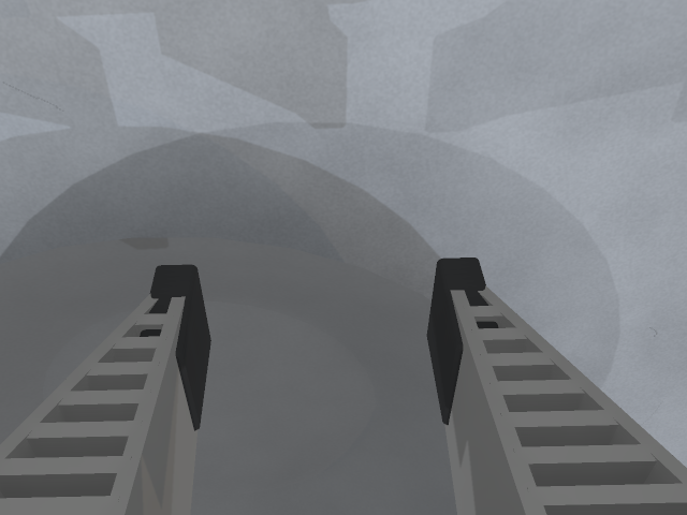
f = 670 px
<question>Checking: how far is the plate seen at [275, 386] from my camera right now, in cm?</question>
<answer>18 cm.</answer>
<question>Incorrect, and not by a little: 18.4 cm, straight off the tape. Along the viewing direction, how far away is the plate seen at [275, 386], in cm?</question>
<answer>18.4 cm.</answer>
